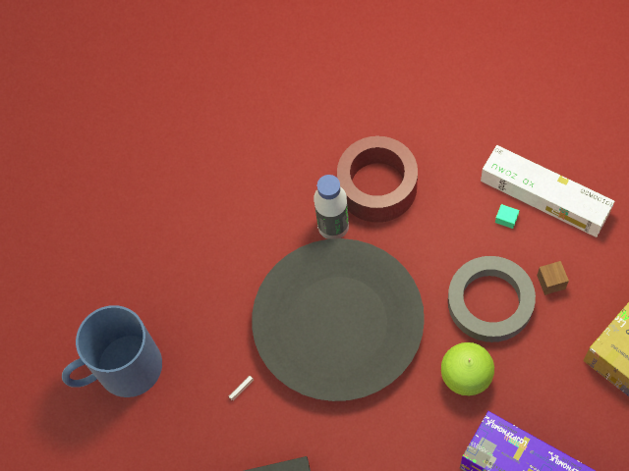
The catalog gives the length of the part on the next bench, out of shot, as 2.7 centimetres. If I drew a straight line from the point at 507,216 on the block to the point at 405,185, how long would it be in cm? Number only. 15
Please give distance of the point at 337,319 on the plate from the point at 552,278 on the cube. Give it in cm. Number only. 29
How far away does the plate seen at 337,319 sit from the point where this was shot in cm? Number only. 152
